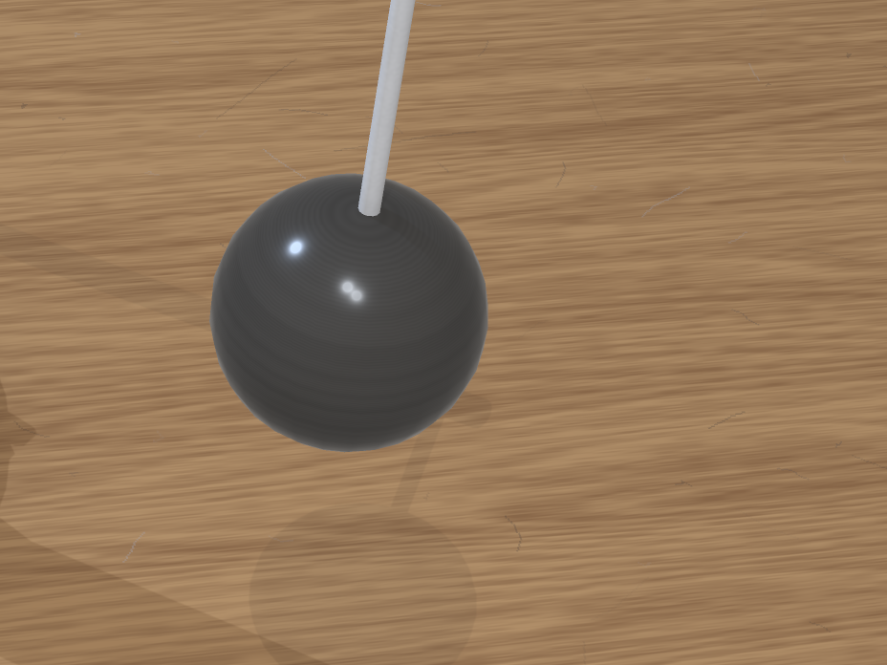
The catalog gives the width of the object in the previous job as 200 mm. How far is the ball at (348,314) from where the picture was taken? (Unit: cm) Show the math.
Real span ~ 4.2 cm
Endpoints: (223, 254), (475, 371)
Span in pixels = sqrt((475 - 223)**2 + (371 - 254)**2) = 278 px
Focal length ~ 2650 px
Depth = focal length * real span / span in pixels = 2650 * 4.2 / 278 = 40.0 cm
